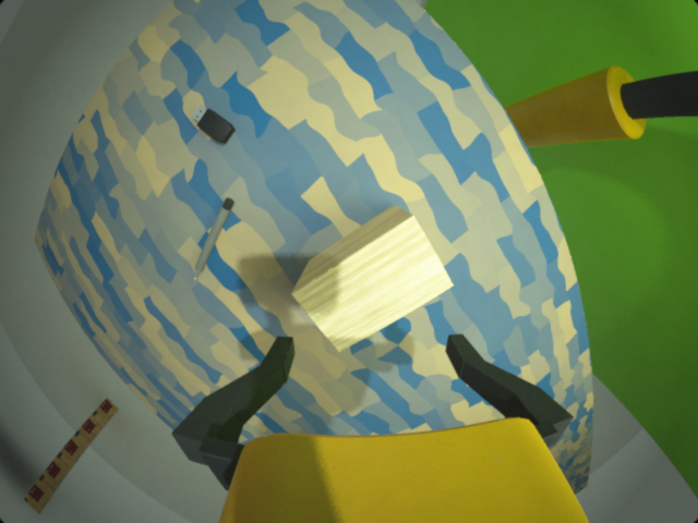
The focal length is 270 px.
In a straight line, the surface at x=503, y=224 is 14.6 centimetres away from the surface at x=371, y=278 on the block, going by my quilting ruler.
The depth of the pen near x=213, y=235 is 21.3 centimetres.
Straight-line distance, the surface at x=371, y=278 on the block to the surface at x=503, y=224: 14.6 centimetres.
